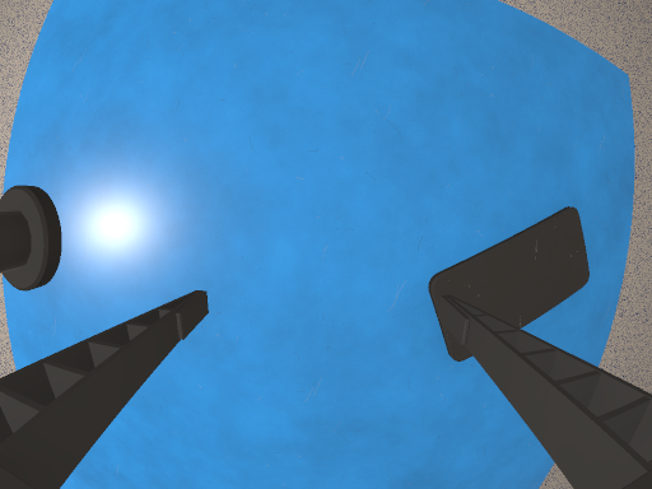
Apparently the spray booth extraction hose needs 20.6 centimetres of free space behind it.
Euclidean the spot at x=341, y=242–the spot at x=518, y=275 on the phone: 13.7 centimetres
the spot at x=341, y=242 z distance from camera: 20.9 centimetres
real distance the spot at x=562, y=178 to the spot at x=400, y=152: 14.7 centimetres
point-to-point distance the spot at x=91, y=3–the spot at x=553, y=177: 43.6 centimetres
